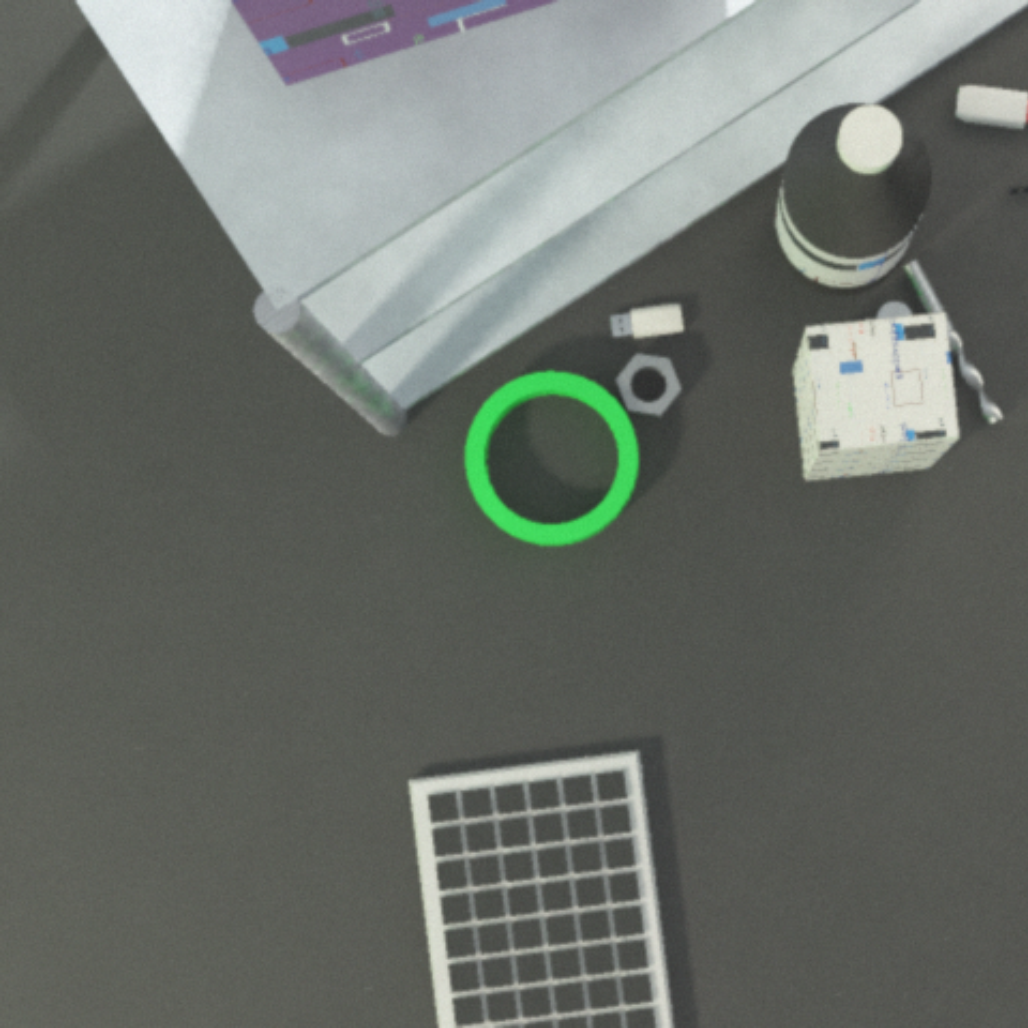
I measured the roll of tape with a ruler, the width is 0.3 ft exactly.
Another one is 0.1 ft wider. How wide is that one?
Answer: 0.4 ft
